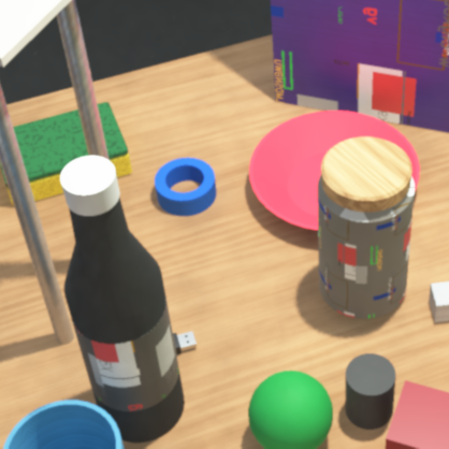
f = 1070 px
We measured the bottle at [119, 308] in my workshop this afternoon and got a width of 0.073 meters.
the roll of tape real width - 0.062 meters
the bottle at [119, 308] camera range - 0.802 meters
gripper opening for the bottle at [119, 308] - 0.073 meters
